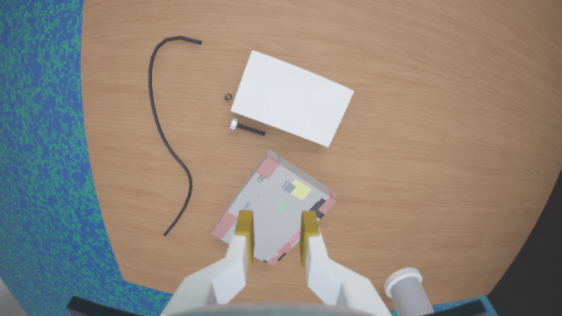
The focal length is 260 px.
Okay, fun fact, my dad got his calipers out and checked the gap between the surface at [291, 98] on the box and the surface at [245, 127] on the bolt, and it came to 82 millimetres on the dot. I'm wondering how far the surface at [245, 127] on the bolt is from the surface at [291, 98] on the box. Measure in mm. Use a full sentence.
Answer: The direct distance between the surface at [291, 98] on the box and the surface at [245, 127] on the bolt works out to 82 millimetres.
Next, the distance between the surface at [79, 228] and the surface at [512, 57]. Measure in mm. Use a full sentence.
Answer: A string stretched from the surface at [79, 228] to the surface at [512, 57] would measure 2541 millimetres.
